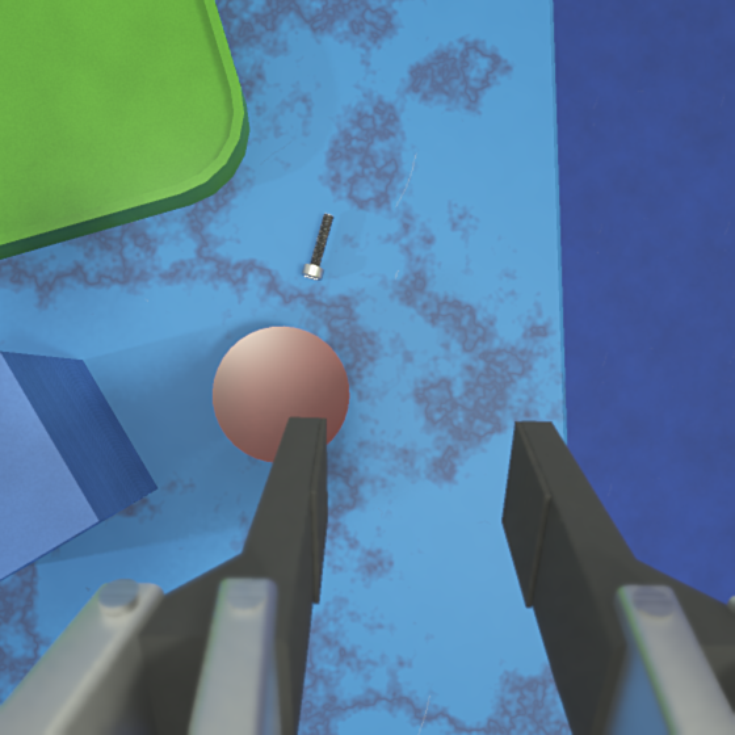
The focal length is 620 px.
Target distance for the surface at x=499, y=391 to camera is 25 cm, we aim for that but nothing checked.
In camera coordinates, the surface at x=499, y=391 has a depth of 22.1 cm.
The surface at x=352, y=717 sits 21.5 cm from the camera.
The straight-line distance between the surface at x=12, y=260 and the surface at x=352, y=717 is 19.9 cm.
